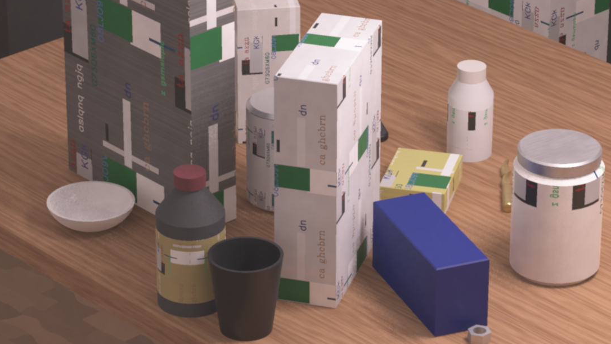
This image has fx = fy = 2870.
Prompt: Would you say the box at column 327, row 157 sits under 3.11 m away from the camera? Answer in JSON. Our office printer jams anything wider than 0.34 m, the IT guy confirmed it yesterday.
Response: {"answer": true}

